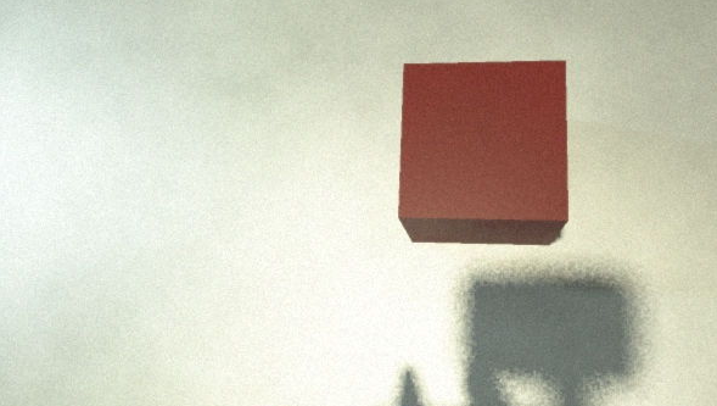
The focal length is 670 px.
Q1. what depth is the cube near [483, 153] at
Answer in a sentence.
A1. The range from the camera to the cube near [483, 153] is 19 centimetres.

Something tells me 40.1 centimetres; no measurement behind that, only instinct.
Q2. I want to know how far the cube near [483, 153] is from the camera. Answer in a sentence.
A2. The camera sees the cube near [483, 153] at a depth of 19 centimetres.

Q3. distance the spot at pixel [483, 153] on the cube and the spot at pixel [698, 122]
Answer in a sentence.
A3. Measured in 3D, the distance from the spot at pixel [483, 153] on the cube to the spot at pixel [698, 122] is 9 centimetres.

